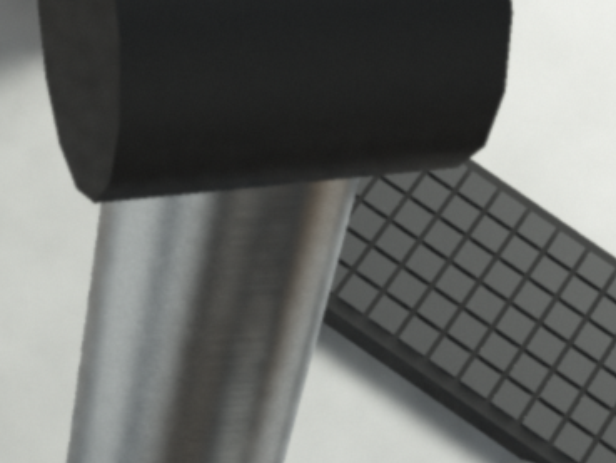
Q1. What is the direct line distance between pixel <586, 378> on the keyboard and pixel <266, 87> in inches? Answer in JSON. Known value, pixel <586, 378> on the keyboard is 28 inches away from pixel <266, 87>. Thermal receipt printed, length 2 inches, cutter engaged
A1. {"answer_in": 28}

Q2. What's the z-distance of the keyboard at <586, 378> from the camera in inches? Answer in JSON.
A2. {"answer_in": 51.7}

